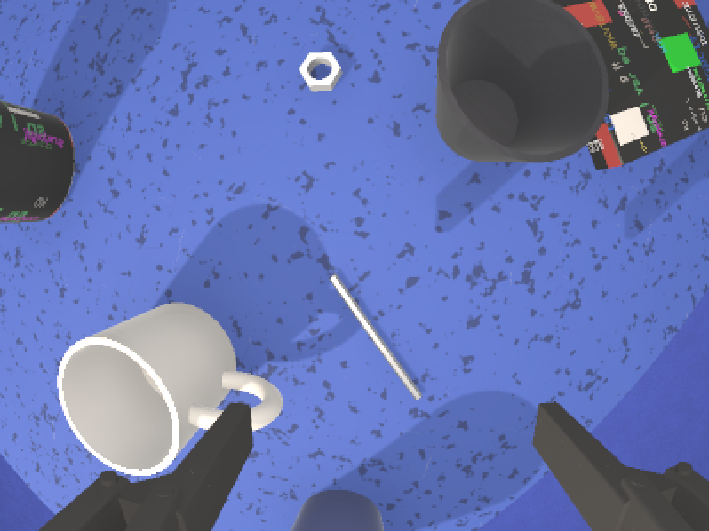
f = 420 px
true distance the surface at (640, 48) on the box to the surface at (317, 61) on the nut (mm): 182
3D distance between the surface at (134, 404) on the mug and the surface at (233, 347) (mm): 70
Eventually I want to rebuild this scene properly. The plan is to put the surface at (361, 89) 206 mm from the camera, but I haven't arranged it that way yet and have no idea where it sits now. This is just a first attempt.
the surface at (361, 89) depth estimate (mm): 209
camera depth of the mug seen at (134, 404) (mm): 209
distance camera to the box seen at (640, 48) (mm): 168
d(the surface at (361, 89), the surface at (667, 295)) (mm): 228
